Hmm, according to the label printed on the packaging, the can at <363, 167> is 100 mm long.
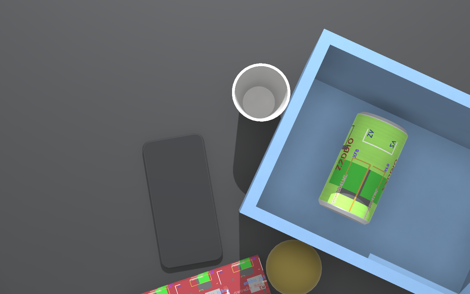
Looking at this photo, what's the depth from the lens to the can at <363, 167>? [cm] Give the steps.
True size = 10.0 cm (your figure)
Edge pixels: (342, 215), (385, 118)
Size in pixels = √((385 − 342)² + (215 − 118)²) = 106 px
Focal length ≈ 840 px
Depth = focal length × true size ÷ size in pixels = 840 × 10.0 ÷ 106 = 79.2 cm
